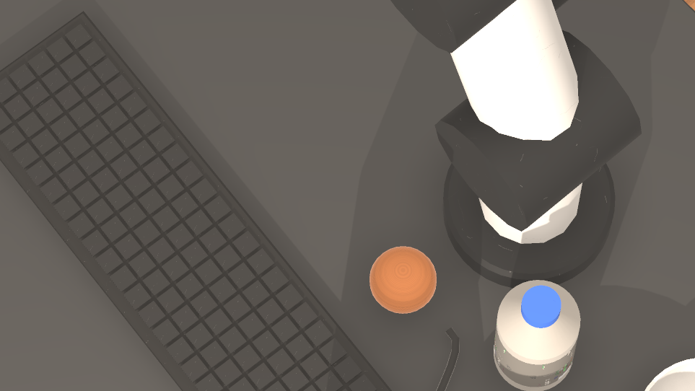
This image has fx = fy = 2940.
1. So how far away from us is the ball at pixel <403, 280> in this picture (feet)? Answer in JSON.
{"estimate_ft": 7.6}
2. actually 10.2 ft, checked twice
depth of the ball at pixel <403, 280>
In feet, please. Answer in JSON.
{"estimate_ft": 10.2}
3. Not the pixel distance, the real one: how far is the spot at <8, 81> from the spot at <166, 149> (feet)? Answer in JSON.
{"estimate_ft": 0.6}
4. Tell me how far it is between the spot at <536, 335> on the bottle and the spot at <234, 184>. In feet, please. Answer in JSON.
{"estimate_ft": 1.4}
